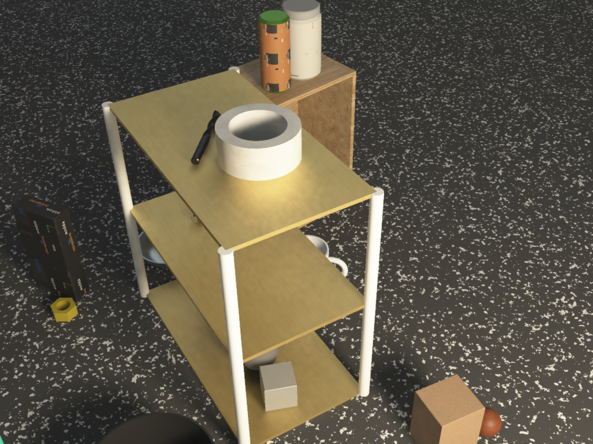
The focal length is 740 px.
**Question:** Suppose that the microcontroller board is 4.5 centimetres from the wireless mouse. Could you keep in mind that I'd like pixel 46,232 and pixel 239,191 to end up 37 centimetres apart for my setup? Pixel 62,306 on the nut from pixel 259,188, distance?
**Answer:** 56.2 centimetres

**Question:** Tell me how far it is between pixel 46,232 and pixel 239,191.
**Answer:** 47.2 centimetres

